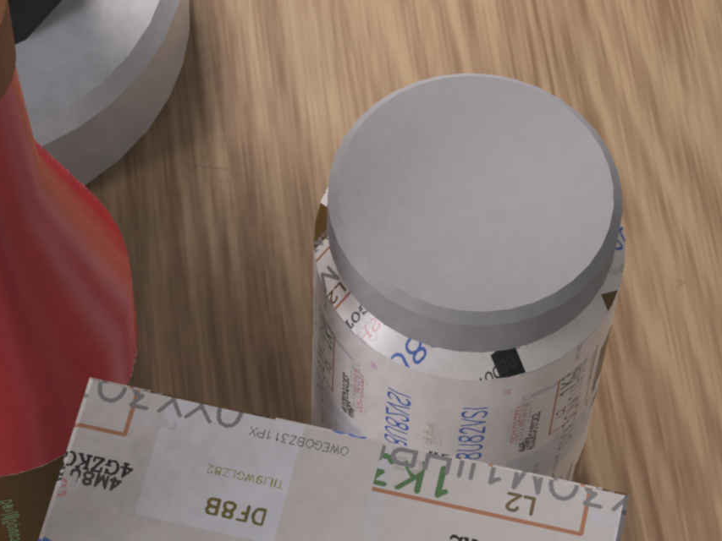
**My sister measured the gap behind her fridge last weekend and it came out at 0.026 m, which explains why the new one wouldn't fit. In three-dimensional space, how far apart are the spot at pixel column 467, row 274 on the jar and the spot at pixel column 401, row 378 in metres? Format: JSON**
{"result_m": 0.03}

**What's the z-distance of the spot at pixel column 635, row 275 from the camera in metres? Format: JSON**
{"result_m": 0.662}

